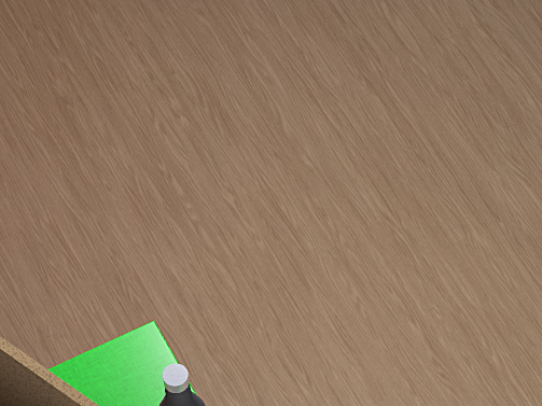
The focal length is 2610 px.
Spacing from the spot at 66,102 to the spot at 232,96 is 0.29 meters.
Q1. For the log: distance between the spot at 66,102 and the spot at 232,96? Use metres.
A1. 0.29 meters, going by the figure you gave.

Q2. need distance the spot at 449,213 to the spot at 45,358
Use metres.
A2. Straight line: 0.72 meters.

